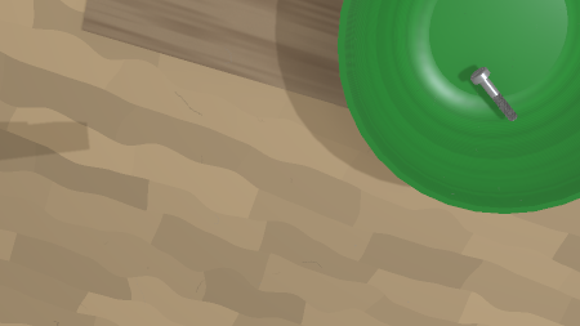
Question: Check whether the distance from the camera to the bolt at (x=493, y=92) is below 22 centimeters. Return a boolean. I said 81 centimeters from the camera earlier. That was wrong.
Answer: false

